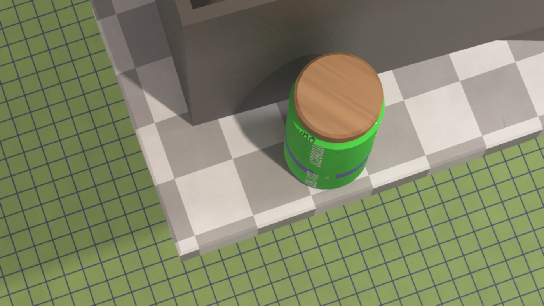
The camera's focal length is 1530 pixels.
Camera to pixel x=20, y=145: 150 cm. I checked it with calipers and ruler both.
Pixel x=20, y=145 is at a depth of 150 cm.
